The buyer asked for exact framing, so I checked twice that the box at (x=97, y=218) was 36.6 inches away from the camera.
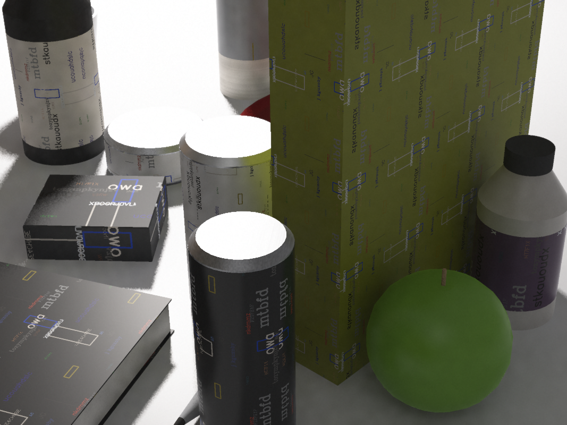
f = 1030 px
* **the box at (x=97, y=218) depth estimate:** 36.6 inches
